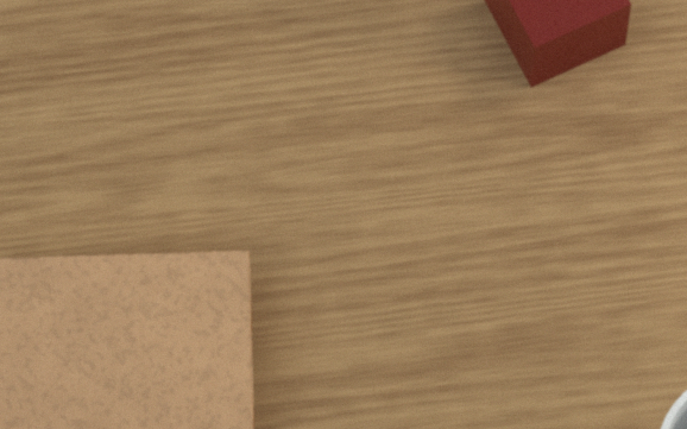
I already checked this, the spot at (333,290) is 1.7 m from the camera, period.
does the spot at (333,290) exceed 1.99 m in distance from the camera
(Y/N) N
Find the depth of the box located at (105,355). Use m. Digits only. 1.67
